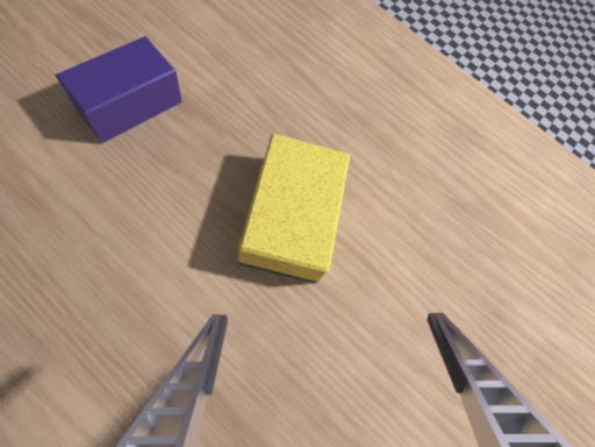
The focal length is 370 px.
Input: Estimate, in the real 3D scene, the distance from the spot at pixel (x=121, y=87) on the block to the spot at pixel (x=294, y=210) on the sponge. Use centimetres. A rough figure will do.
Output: 15 cm.
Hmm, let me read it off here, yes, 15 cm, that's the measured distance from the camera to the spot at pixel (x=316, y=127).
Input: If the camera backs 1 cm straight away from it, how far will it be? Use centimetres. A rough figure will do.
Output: 16 cm.
